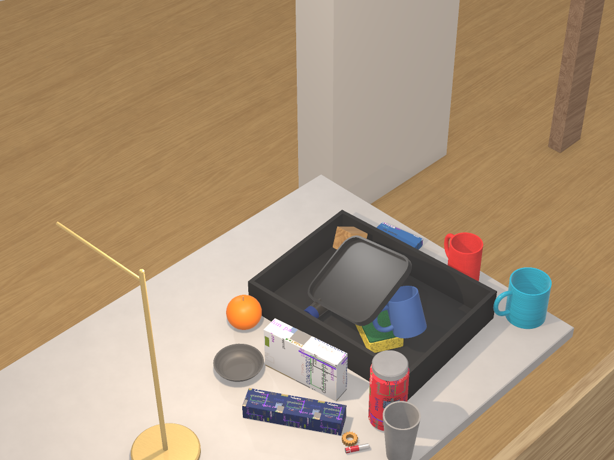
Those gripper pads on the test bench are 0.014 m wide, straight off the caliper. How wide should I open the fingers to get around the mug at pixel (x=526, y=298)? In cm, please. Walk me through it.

Distance ≈ 230.5 cm
Endpoints: (508, 286), (547, 309)
Size in the image = √((547 - 508)² + (309 - 286)²) = 45 px
Focal length ≈ 1160 px
True size = distance × size in the image / focal length = 230.5 × 45 / 1160 = 8.9 cm
